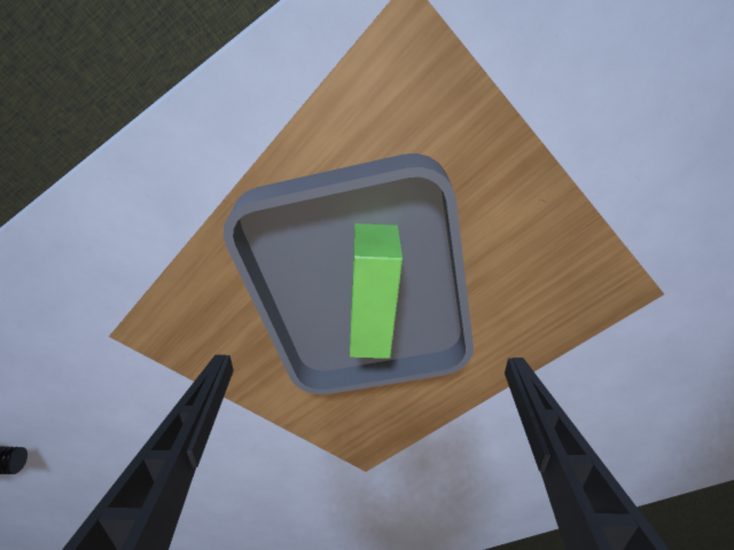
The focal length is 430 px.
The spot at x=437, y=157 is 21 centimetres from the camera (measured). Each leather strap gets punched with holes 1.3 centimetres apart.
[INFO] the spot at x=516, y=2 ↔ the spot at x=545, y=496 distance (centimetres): 39.8
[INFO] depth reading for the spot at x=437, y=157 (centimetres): 21
